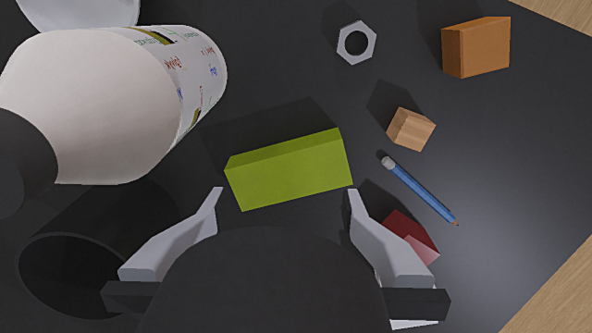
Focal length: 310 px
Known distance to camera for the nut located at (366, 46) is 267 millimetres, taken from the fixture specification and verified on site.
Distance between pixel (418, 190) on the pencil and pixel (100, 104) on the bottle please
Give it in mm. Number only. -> 302
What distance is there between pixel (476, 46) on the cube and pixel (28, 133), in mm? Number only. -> 285
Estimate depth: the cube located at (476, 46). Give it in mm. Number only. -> 243
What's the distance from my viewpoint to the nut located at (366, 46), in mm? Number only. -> 267
